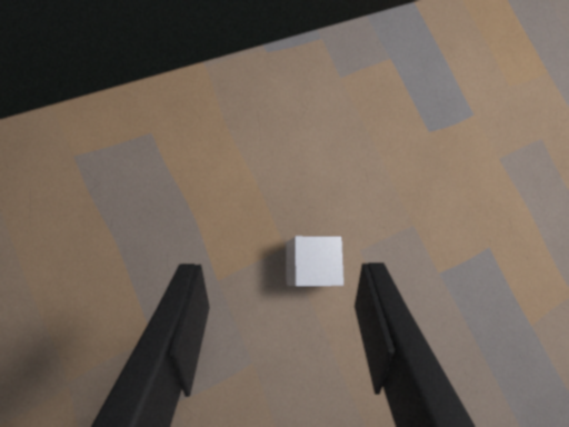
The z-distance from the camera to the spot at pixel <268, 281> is 0.216 m.
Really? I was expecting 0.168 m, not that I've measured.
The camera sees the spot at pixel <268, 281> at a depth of 0.216 m.
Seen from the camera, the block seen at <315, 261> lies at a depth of 0.195 m.
